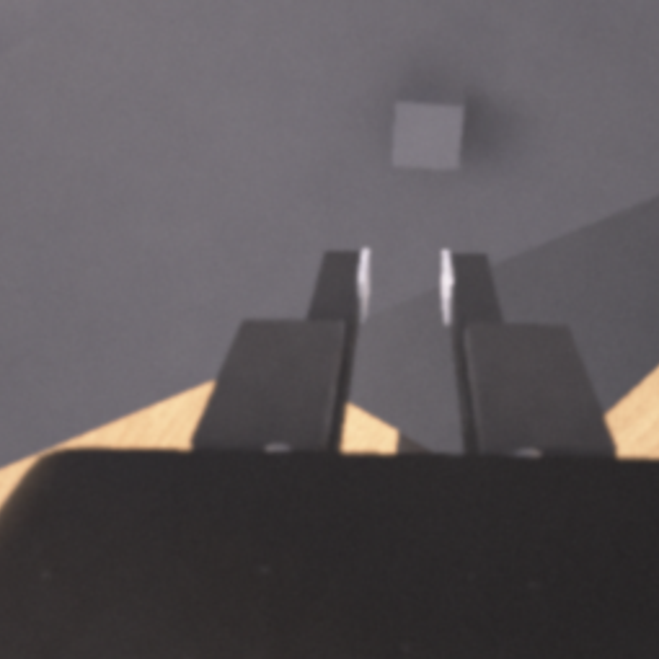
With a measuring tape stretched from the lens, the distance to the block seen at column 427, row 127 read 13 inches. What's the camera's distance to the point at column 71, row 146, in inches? ~16 inches
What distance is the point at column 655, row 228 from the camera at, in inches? ~15 inches
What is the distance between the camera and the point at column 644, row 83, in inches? ~13 inches
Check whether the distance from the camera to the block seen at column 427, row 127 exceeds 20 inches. no
